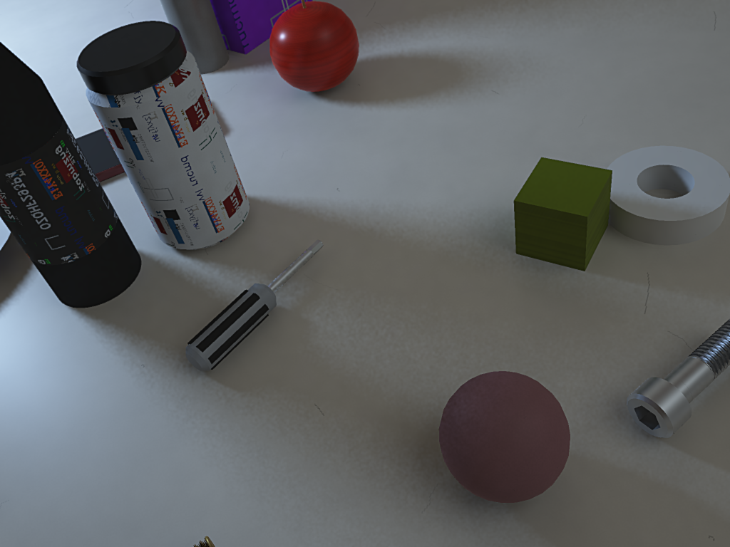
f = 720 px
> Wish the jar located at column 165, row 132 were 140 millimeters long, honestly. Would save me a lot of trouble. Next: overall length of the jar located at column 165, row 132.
145 millimeters.
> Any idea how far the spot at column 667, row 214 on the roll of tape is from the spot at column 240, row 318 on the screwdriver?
251 millimeters.
